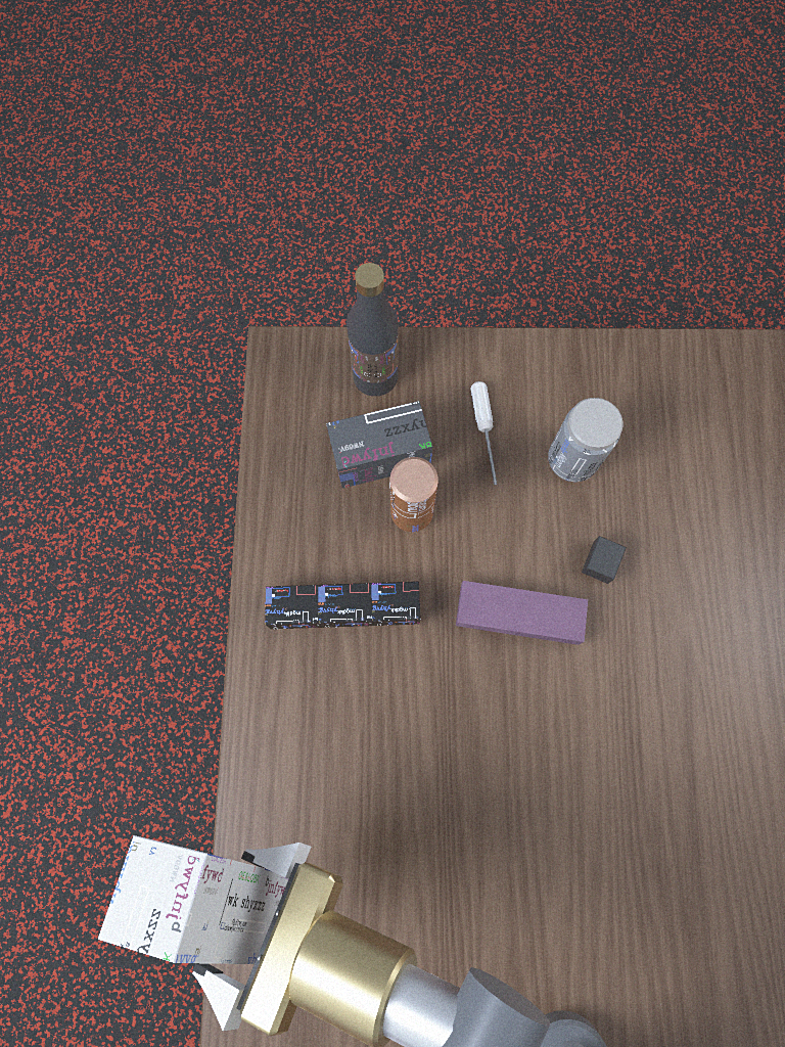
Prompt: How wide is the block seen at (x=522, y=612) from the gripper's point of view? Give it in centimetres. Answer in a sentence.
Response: The true width of the block seen at (x=522, y=612) is 5.5 cm.

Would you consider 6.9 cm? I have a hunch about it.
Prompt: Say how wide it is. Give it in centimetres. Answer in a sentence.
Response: The width across the block seen at (x=522, y=612) works out to 5.5 cm.

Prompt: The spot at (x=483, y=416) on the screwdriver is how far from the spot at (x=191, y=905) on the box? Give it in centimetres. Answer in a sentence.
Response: A string stretched from the spot at (x=191, y=905) on the box to the spot at (x=483, y=416) on the screwdriver would measure 65.2 cm.

